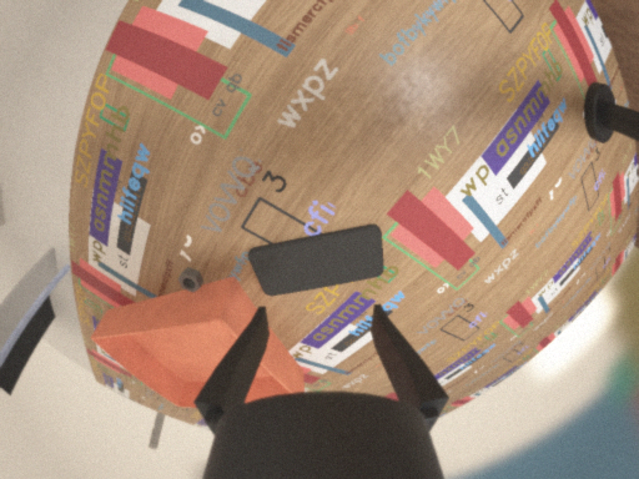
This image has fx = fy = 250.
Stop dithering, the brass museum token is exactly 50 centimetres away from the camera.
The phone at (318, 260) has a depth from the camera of 26.2 centimetres.
